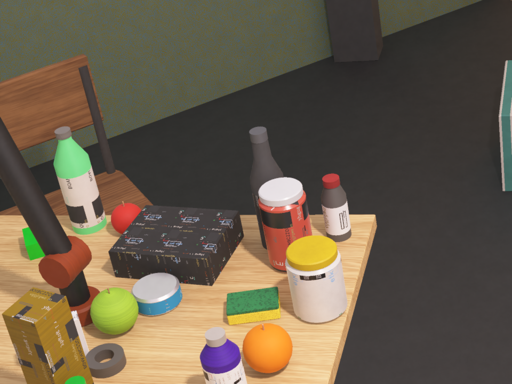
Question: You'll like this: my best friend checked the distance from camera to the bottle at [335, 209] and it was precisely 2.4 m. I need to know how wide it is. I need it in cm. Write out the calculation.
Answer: Distance from the camera ≈ 240.0 cm (as stated)
Endpoints: (323, 209), (347, 206)
Apparent size = sqrt((347 - 323)^2 + (209 - 206)^2) = 24 px
Focal length ≈ 1040 px
True size = distance from the camera * apparent size / focal length = 240.0 * 24 / 1040 = 5.5 cm
